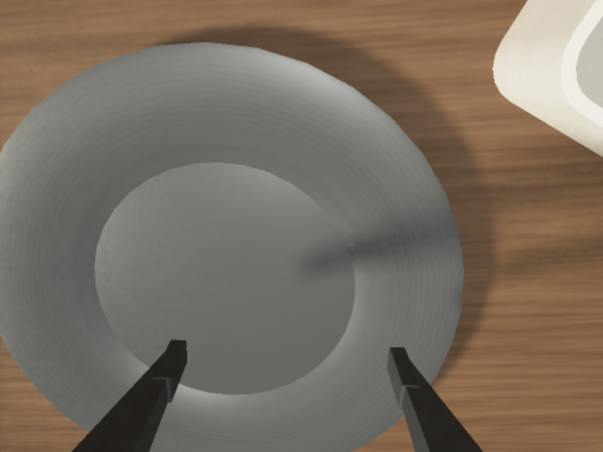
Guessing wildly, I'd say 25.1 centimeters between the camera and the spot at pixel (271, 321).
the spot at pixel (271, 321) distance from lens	20.1 centimeters
